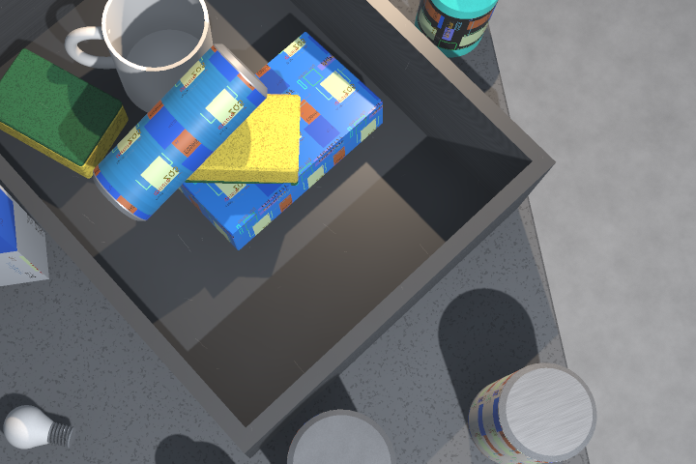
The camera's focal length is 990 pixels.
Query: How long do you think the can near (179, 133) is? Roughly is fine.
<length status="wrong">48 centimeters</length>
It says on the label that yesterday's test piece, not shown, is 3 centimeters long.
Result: Along its longest axis, the can near (179, 133) measures 13 centimeters.
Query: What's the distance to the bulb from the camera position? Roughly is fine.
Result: The bulb sits 75 centimeters from the camera.
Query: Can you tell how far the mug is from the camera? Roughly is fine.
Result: The camera sees the mug at a depth of 85 centimeters.
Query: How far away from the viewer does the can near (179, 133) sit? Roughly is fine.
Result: The z-distance from the camera to the can near (179, 133) is 69 centimeters.
